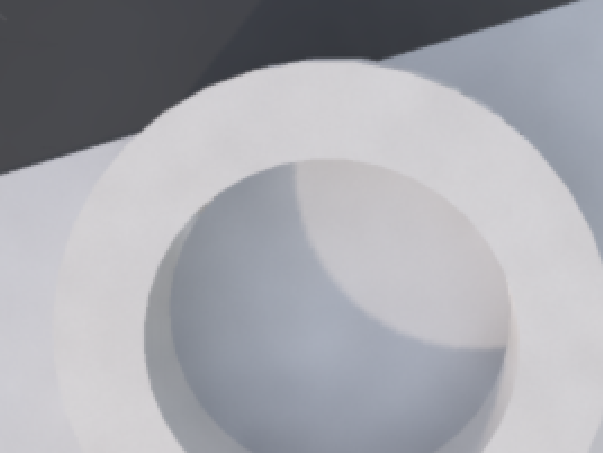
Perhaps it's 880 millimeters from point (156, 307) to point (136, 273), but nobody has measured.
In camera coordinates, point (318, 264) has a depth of 250 millimeters.
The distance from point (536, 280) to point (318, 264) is 52 millimeters.
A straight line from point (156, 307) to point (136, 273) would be 14 millimeters long.
